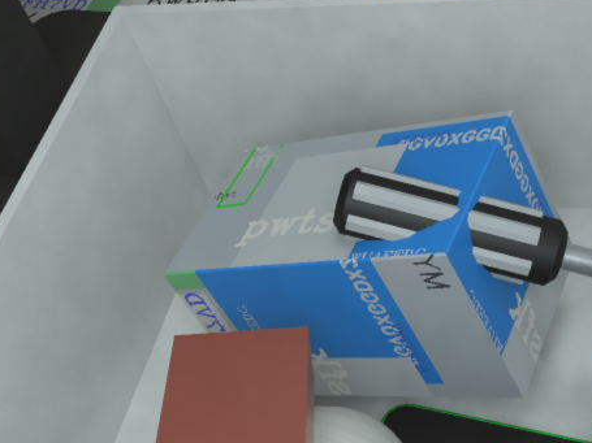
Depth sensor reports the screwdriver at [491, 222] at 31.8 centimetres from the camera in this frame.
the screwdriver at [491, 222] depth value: 31.8 centimetres.
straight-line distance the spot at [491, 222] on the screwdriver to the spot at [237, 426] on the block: 9.5 centimetres.
